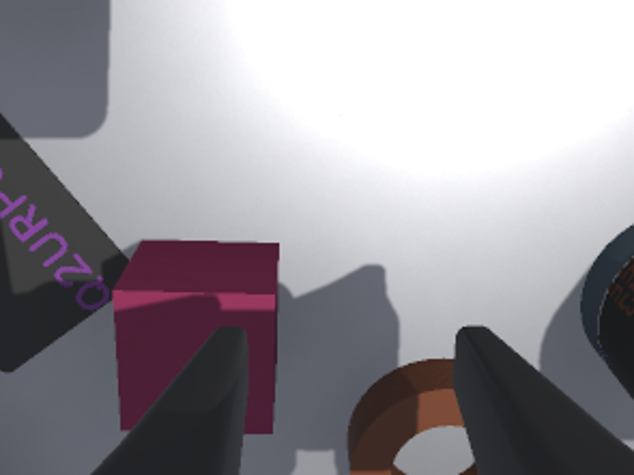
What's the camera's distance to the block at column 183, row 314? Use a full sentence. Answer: Measured from the camera, the block at column 183, row 314 is 194mm away.
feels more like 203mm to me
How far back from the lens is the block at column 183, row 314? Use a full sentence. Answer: Along the camera's viewing axis, the block at column 183, row 314 is 194mm out.
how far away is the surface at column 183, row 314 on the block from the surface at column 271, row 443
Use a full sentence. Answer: Measured point to point, the surface at column 183, row 314 on the block and the surface at column 271, row 443 are 75mm apart.
